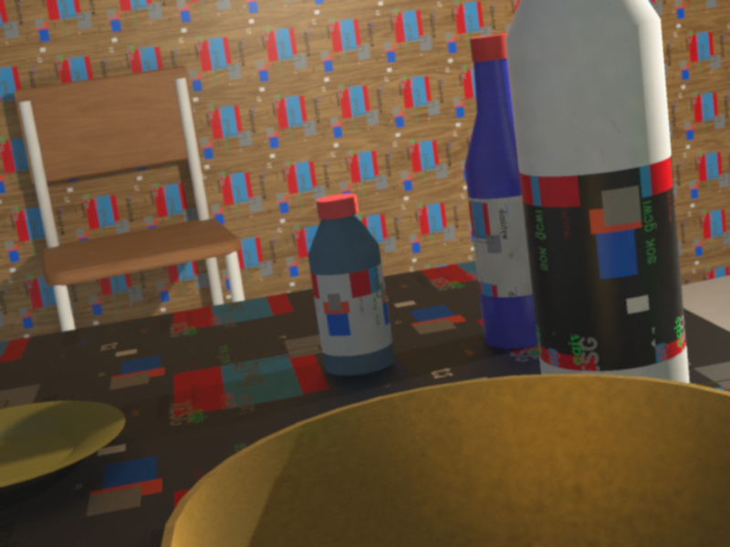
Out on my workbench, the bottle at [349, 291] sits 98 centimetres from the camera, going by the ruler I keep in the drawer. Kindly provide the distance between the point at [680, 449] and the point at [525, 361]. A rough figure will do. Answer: about 49 centimetres
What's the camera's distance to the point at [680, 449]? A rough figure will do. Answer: about 48 centimetres
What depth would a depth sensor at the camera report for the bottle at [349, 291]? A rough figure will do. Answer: 98 centimetres
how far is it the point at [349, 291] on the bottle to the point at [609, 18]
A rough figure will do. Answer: about 35 centimetres
